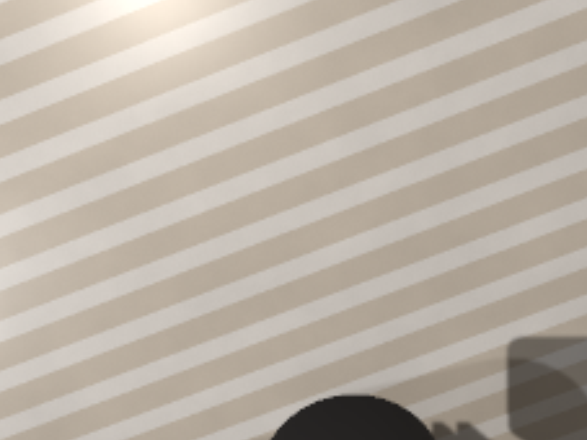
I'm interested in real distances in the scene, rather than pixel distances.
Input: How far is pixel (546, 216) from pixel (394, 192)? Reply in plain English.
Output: Looks like 70 mm.
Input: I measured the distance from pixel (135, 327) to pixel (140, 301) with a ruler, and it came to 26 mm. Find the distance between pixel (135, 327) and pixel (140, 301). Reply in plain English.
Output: Straight line: 26 mm.
